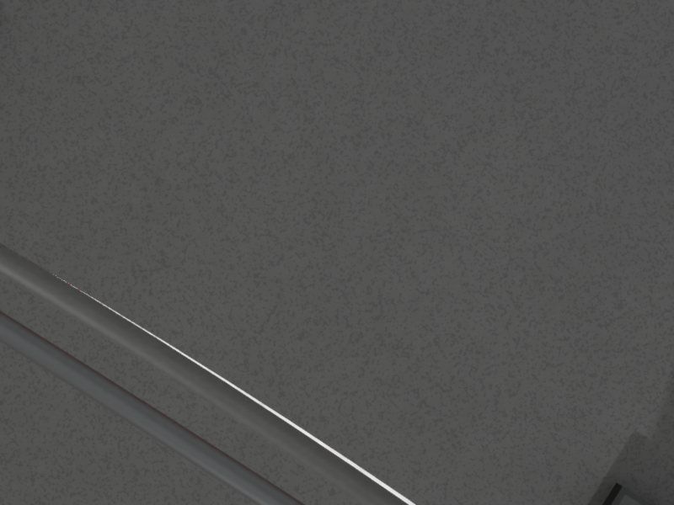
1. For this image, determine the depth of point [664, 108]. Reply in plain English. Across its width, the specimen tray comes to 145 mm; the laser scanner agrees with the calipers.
It's 510 mm away.
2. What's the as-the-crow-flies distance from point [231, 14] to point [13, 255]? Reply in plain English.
I get 197 mm.
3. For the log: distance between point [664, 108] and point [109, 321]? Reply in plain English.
Straight line: 262 mm.
